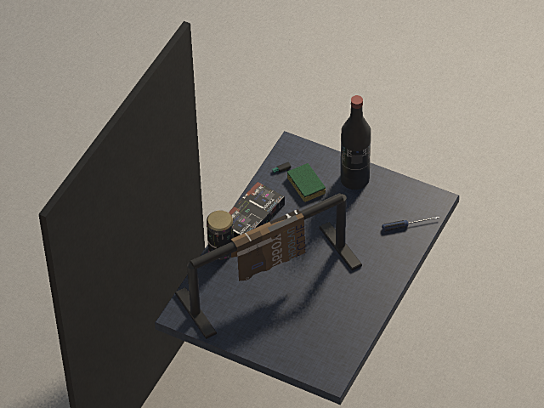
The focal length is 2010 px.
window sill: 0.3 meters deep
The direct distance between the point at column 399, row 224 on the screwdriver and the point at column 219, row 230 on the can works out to 0.5 meters.
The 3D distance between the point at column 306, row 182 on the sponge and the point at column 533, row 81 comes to 1.8 meters.
